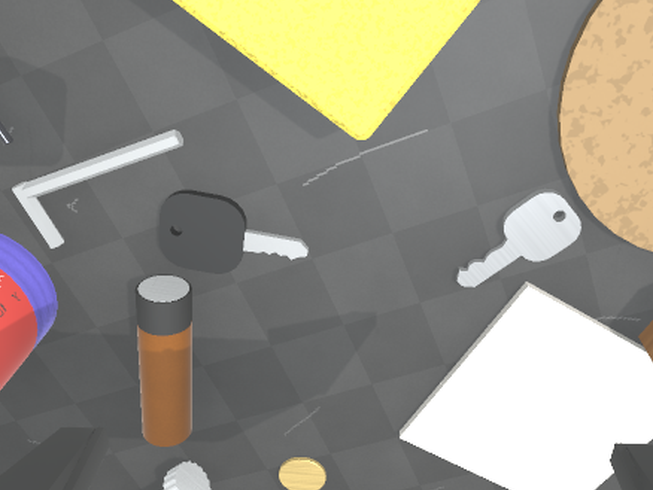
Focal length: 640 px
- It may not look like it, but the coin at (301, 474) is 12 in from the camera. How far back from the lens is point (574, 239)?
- 9 in.
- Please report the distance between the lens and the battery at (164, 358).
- 10 in.
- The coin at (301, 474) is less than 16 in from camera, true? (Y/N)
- Y.
